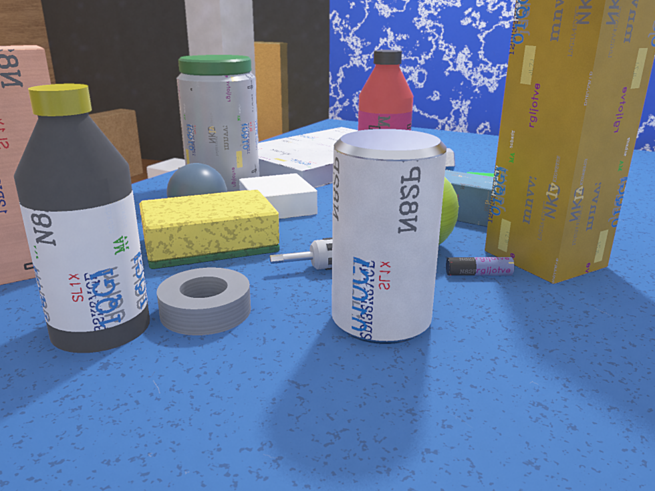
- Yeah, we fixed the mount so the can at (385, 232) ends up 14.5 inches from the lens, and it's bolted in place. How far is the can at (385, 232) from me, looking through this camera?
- 14.5 inches.
